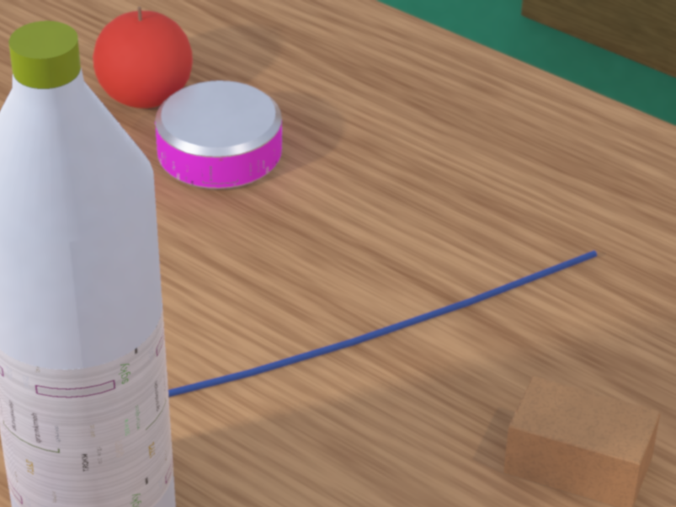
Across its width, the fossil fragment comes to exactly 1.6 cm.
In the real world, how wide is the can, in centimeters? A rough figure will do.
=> 8
